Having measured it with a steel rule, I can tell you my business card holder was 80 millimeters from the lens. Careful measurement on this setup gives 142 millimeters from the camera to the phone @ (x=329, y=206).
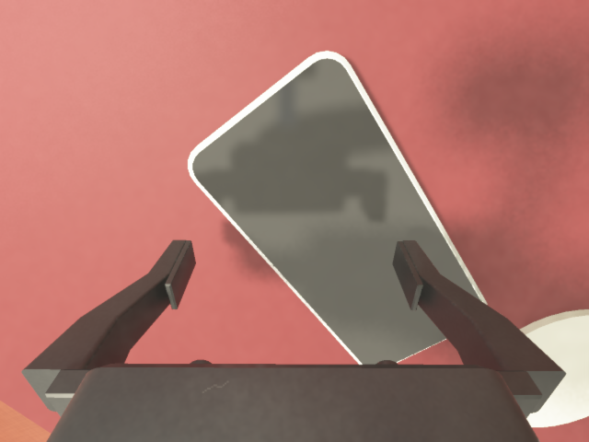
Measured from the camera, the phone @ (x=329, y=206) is 142 millimeters away.
